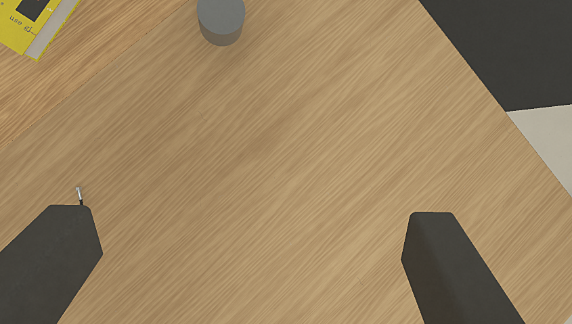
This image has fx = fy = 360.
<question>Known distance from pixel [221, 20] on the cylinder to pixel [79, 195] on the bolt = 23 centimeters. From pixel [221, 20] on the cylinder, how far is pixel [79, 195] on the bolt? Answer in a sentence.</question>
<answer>I get 23 centimeters.</answer>
